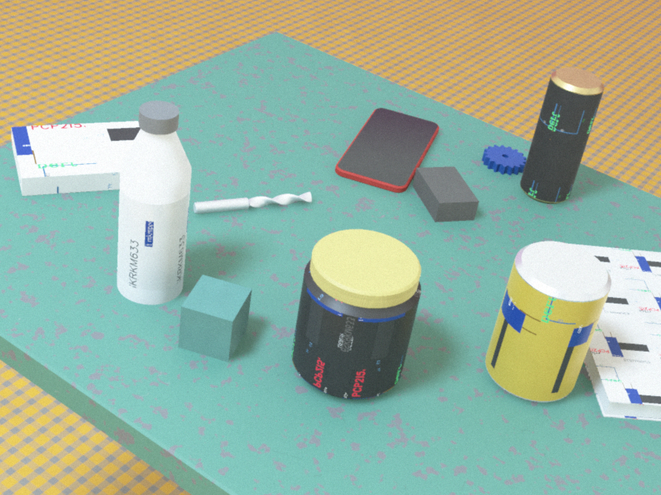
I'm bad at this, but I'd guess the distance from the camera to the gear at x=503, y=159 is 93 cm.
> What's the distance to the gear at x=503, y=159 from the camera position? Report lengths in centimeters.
111.8 cm.
